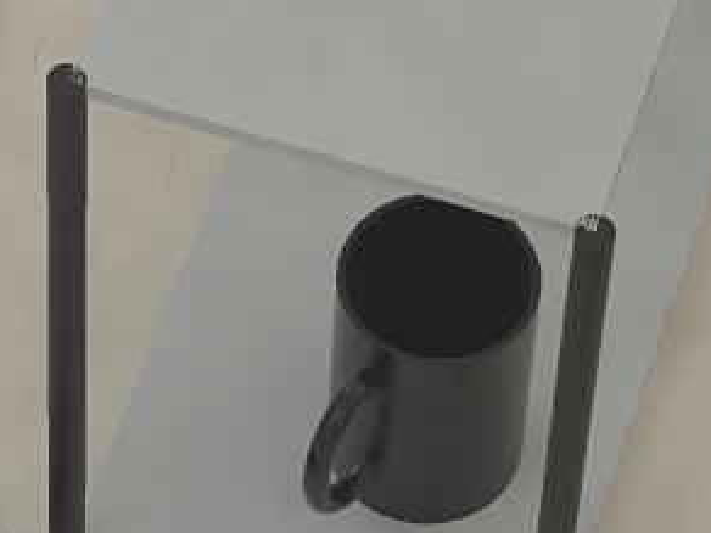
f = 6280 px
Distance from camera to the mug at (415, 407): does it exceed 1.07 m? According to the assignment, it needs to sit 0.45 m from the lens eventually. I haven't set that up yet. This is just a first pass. Yes.
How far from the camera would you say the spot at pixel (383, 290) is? 2.33 m.
